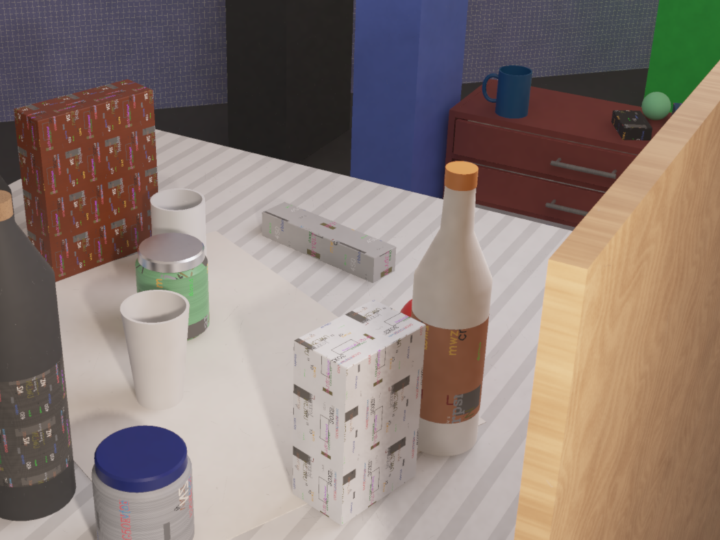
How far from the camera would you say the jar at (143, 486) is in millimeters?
999 mm
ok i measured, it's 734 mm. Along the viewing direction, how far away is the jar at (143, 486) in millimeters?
734 mm
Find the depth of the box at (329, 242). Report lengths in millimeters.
1133 mm
